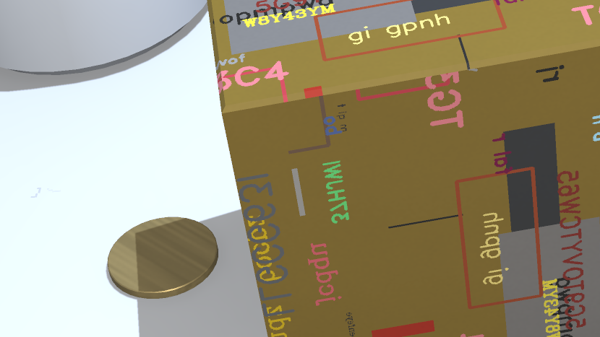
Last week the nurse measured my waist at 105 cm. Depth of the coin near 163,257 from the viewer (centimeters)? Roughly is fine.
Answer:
Looks like 36 cm.
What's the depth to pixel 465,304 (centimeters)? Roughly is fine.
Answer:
Approximately 31 cm.
